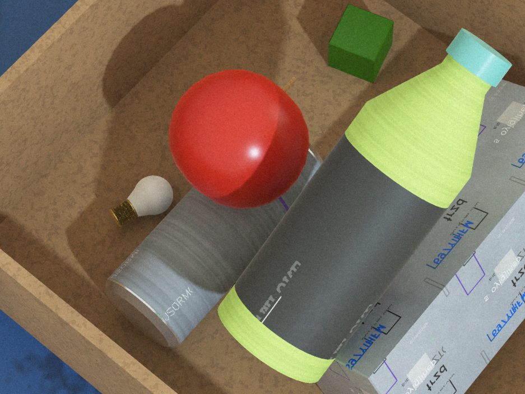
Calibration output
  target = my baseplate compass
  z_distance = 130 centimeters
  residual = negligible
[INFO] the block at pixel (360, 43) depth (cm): 94
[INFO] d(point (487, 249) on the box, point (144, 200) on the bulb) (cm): 21
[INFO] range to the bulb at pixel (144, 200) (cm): 90
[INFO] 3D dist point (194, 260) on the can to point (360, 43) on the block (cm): 17
